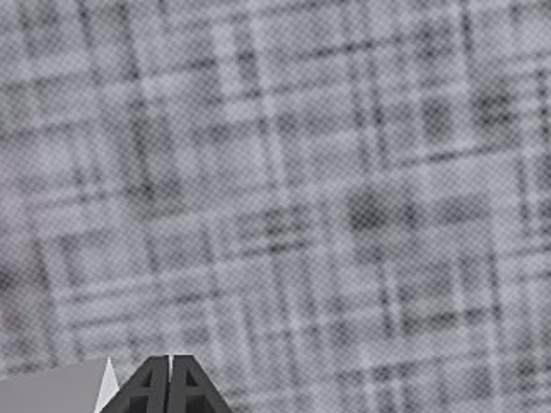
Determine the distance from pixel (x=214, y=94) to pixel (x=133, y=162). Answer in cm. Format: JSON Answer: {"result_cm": 3.1}
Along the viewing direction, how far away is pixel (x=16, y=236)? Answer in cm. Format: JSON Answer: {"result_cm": 24.1}
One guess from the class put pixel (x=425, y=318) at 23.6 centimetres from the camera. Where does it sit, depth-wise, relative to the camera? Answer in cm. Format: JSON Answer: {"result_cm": 25.8}
